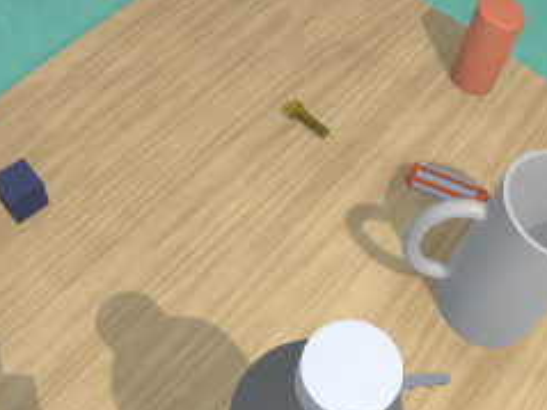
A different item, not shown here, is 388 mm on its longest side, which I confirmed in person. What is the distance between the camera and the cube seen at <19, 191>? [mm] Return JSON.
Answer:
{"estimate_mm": 420}
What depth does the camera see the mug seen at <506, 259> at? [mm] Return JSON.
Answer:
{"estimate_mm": 353}
